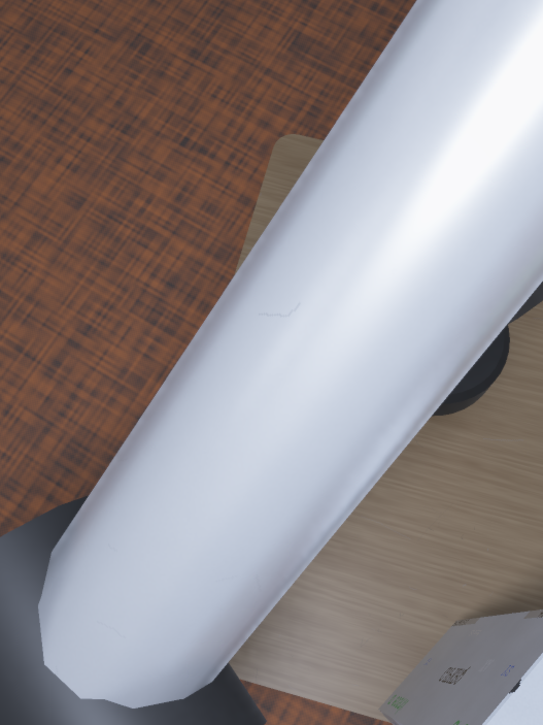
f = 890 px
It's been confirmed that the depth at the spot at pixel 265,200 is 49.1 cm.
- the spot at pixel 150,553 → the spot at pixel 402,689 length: 28.3 cm
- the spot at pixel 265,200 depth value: 49.1 cm
